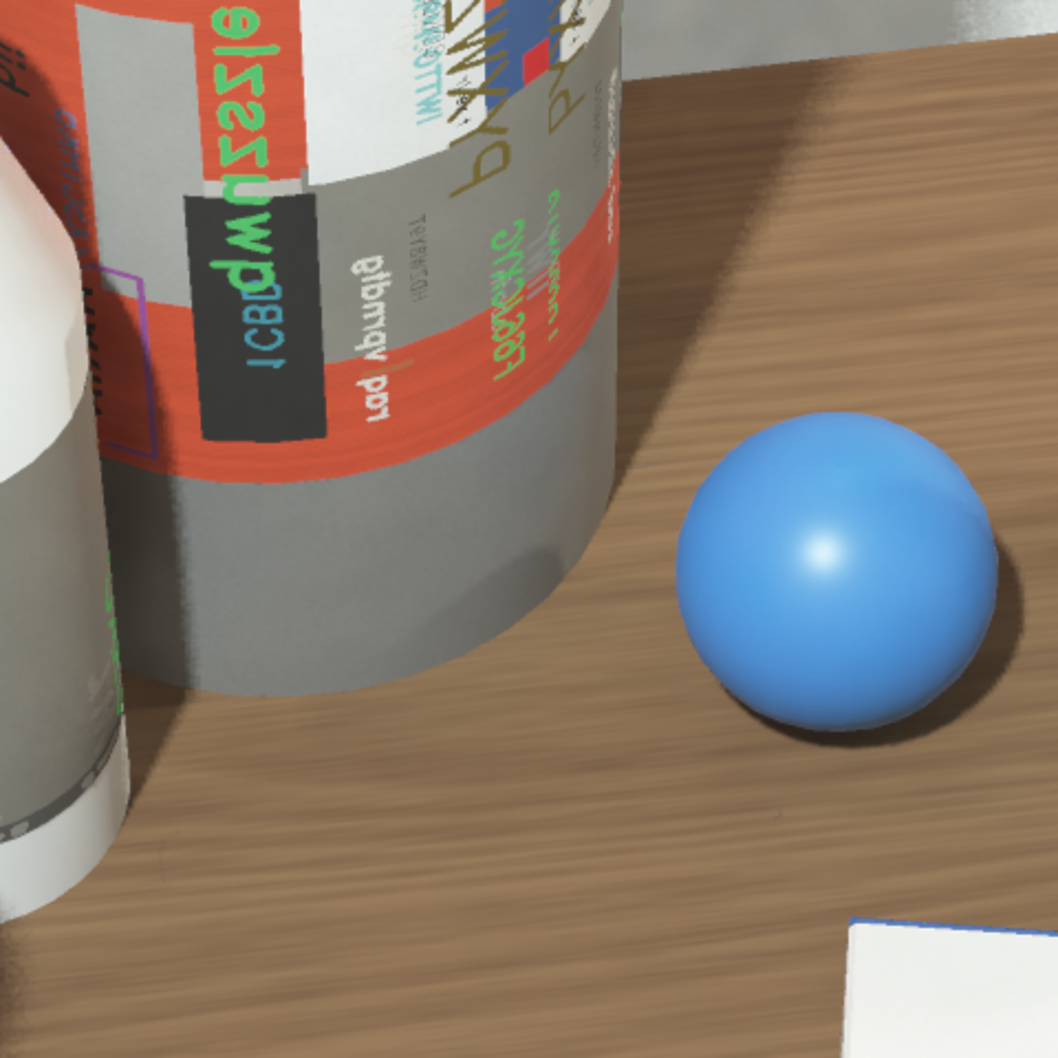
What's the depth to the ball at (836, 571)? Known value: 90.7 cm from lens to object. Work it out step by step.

Depth = 90.7 cm (your figure)
There's nothing to calculate: the depth is 90.7 cm.
